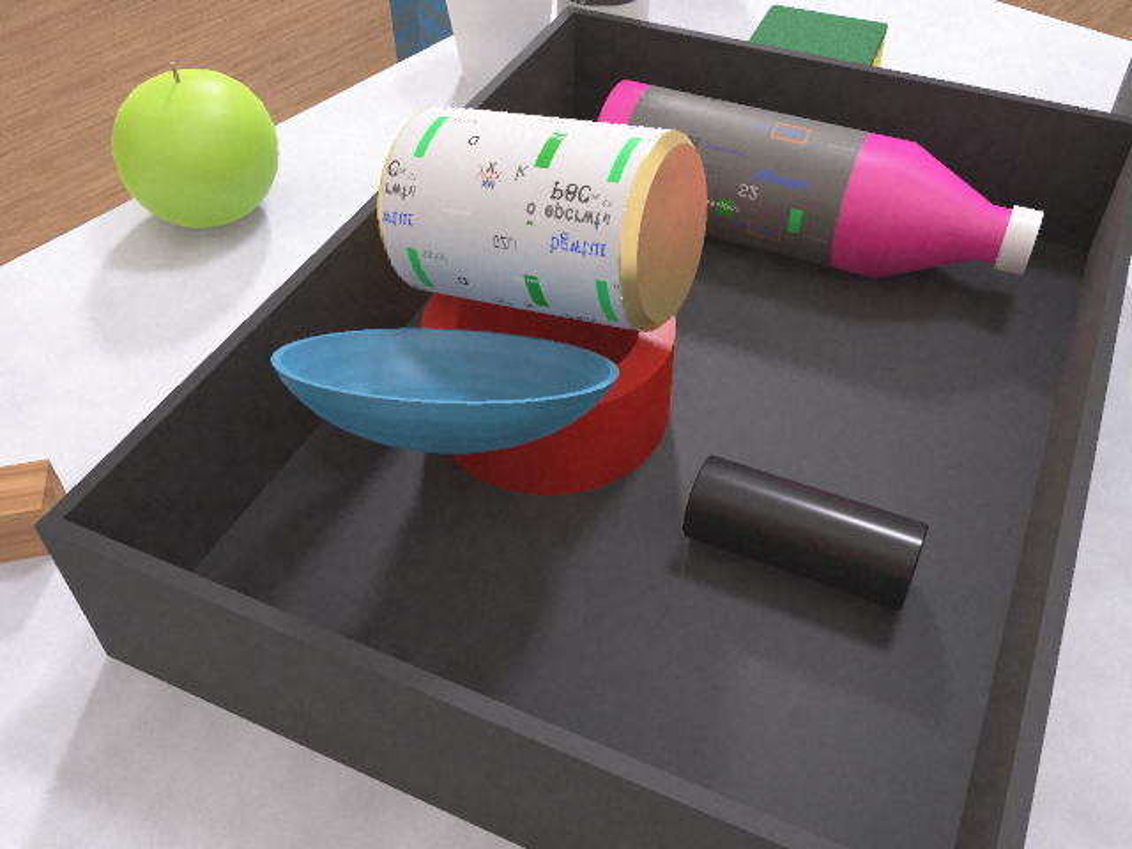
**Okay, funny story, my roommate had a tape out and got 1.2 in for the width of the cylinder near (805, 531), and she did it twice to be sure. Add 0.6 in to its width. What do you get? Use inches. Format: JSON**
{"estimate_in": 1.8}

